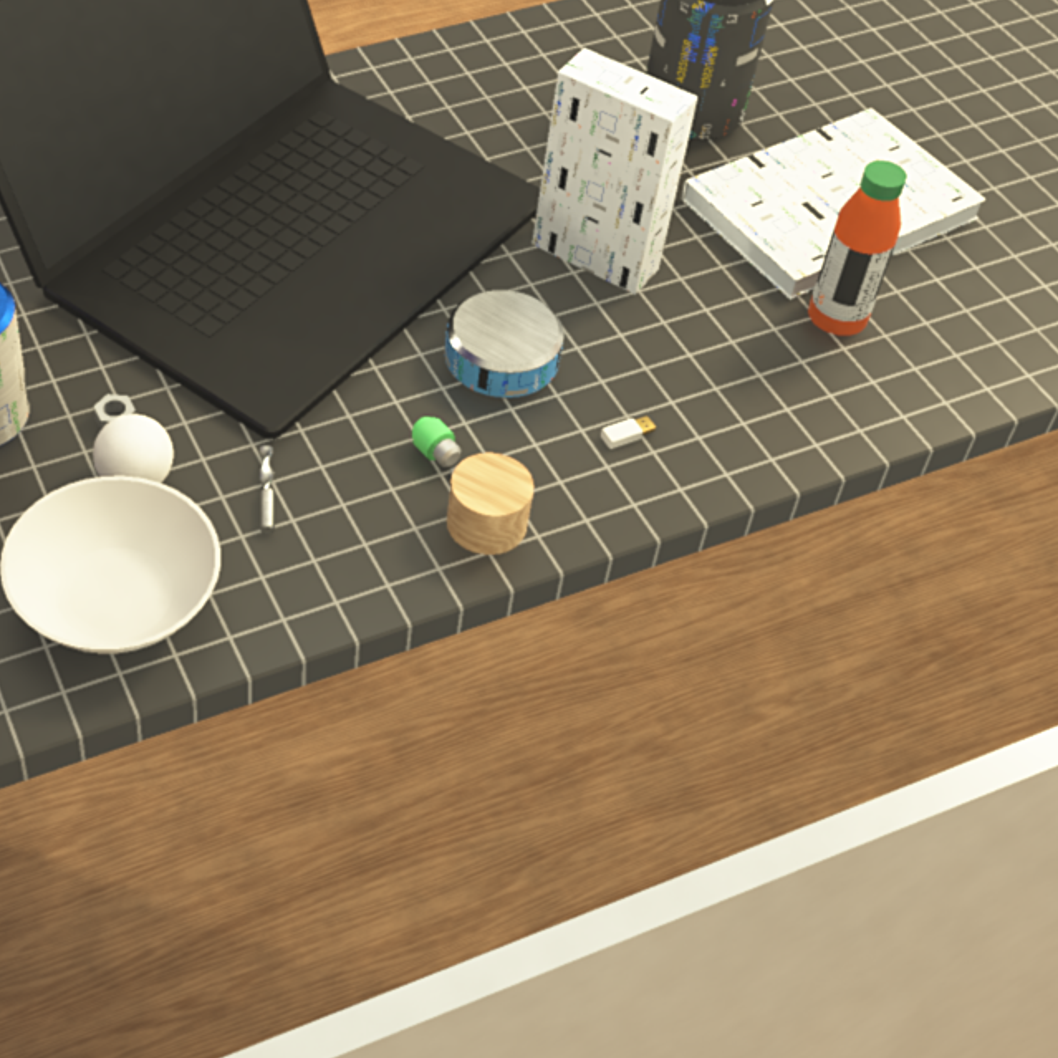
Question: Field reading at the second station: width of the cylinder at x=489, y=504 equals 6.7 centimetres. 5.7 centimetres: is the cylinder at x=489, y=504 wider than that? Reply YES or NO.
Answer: YES

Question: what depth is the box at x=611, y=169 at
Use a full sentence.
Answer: Relative to the camera, the box at x=611, y=169 sits at a depth of 166.8 centimetres.

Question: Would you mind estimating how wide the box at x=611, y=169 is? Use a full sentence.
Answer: In reality, the box at x=611, y=169 is 12.8 centimetres wide.

